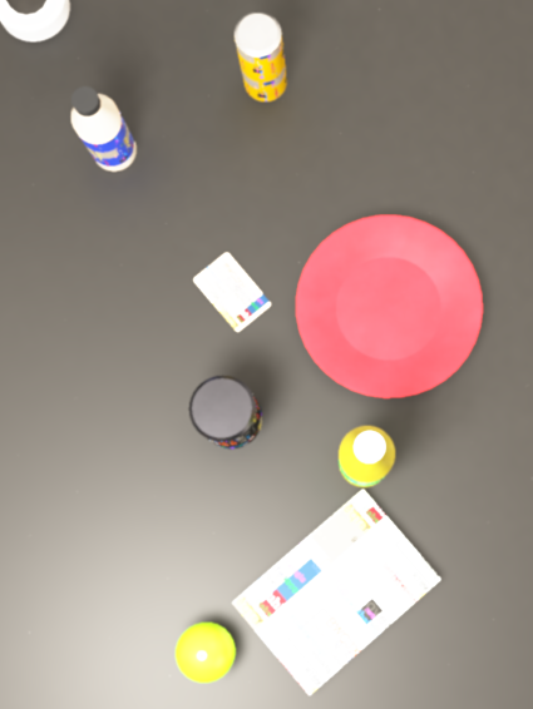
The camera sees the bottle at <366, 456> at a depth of 101 cm.
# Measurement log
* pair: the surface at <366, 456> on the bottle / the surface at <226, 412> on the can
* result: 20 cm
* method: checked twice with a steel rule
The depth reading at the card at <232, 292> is 127 cm.
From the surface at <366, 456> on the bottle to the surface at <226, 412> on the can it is 20 cm.
